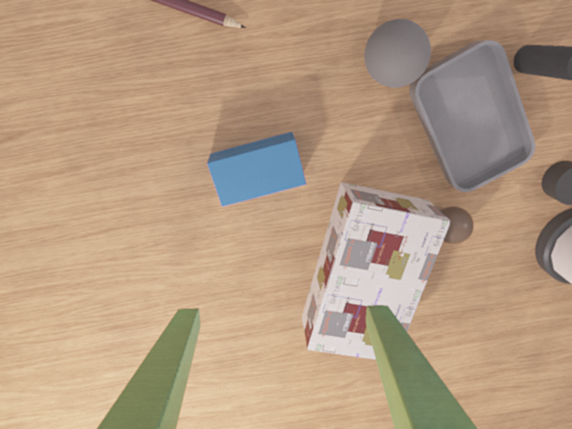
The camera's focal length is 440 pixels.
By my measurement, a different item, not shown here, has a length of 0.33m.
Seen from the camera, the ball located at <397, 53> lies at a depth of 0.36m.
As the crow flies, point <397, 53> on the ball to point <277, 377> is 0.4m.
